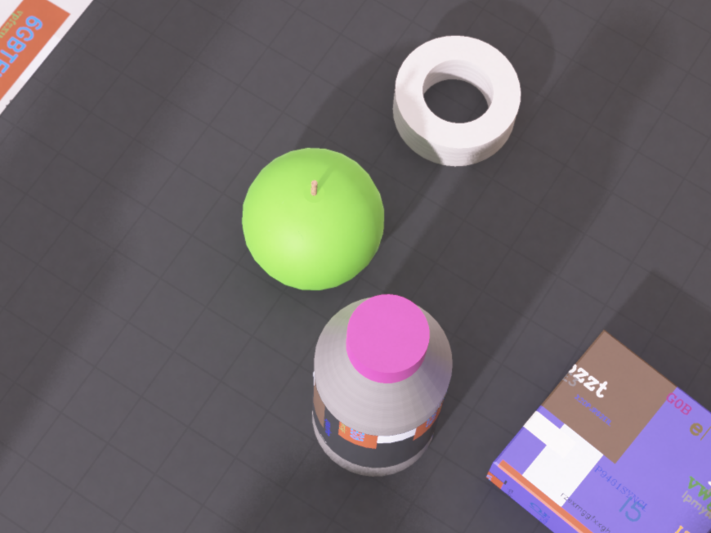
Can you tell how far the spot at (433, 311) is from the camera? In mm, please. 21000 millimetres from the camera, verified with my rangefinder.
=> 21000 millimetres can't be right. It looks like about 706 millimetres.
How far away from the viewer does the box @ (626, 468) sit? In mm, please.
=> 656 millimetres
